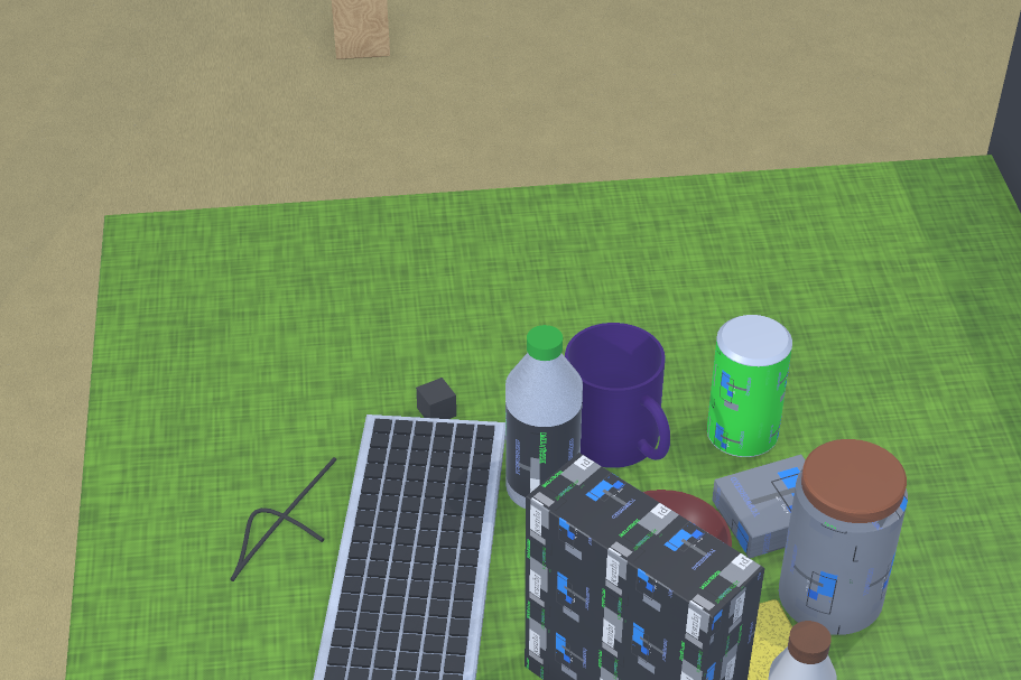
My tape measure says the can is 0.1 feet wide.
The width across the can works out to 0.1 feet.
